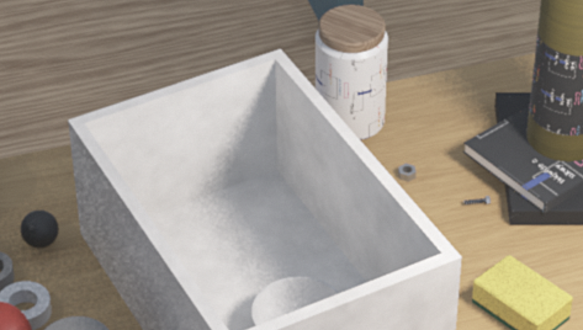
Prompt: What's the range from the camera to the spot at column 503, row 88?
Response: 225 cm

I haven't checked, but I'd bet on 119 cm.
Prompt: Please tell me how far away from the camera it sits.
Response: 225 cm

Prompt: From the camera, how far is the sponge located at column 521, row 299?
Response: 192 cm

